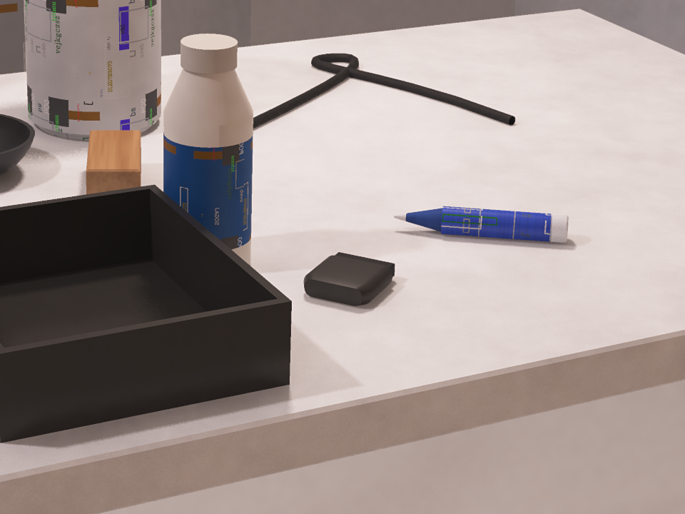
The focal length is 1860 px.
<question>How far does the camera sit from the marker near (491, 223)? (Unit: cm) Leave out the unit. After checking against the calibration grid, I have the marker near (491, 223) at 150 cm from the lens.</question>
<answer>150</answer>
